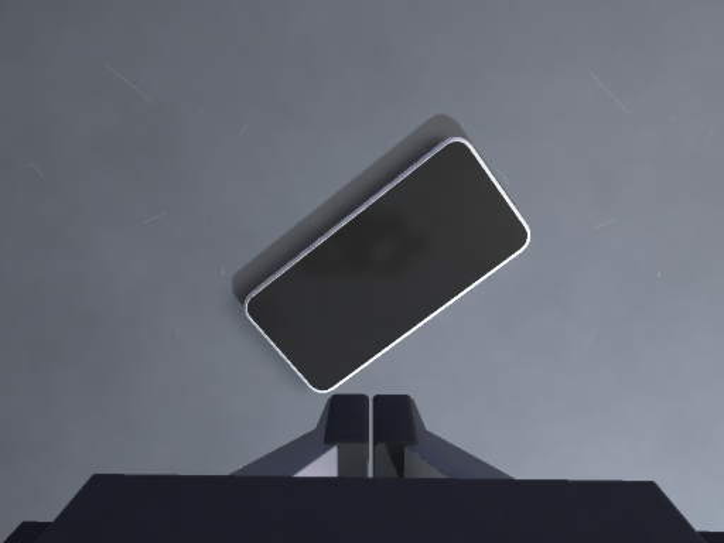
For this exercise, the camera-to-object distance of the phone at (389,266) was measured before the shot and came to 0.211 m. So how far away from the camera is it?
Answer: It's 0.211 m.
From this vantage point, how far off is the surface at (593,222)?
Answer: 0.216 m from the camera.
